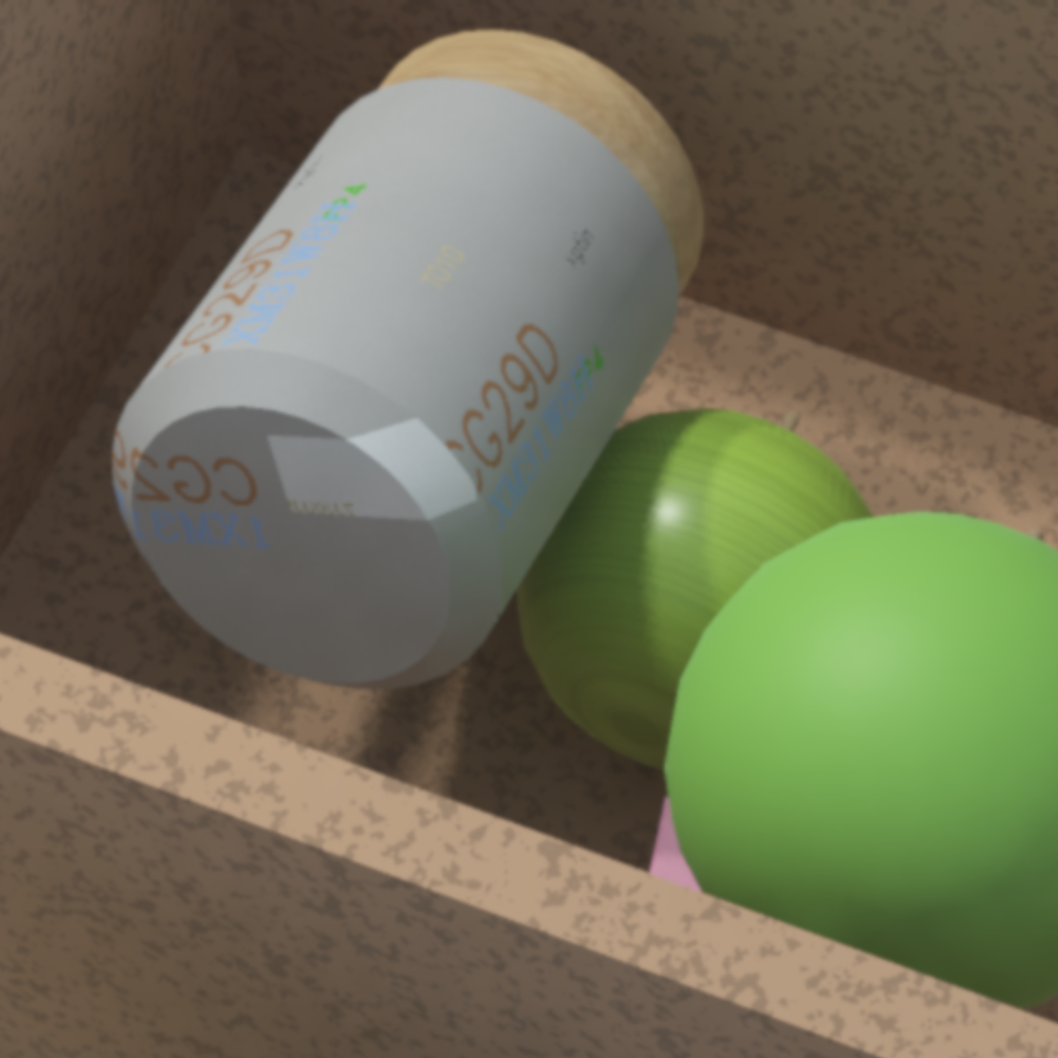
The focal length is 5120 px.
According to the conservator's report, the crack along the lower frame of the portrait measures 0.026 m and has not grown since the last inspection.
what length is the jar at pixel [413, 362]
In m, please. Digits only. 0.111
